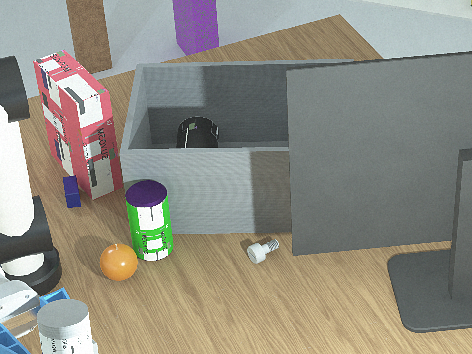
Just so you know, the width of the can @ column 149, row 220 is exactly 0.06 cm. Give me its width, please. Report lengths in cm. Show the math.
0.06 cm can't be right, so I'll go by the picture.
Distance from the camera: about 188.6 cm
Edge pixels: (129, 223), (169, 217)
Size in the image = sqrt((169 - 129)^2 + (223 - 217)^2) = 40 px
Focal length: about 1180 px
Actual size = distance from the camera * size in the image / focal length = 188.6 * 40 / 1180 = 6.4 cm
